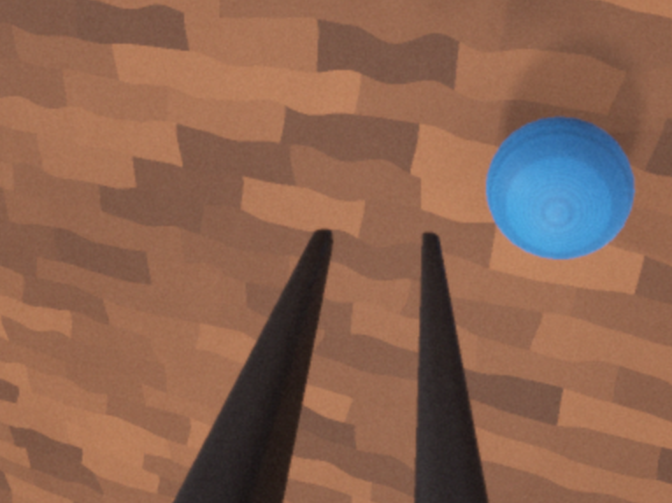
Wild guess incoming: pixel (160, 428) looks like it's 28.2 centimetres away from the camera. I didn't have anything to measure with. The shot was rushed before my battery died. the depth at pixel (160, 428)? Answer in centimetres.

Roughly 30.2 centimetres

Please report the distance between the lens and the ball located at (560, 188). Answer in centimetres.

Roughly 12.1 centimetres

